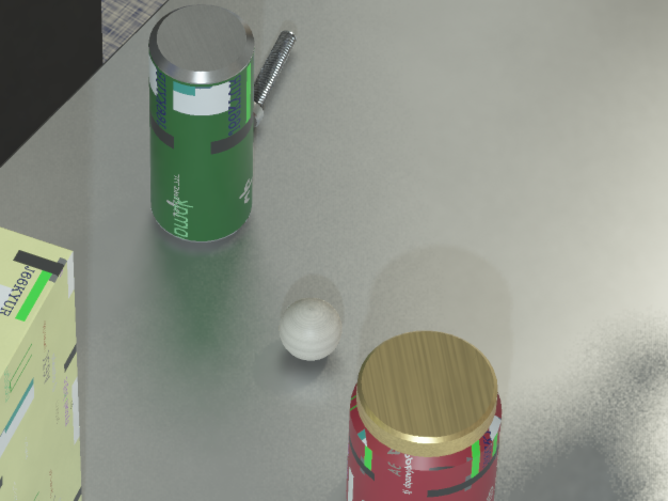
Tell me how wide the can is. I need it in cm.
5
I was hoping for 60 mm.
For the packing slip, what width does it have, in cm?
5
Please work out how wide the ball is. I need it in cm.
3
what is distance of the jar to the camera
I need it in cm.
199
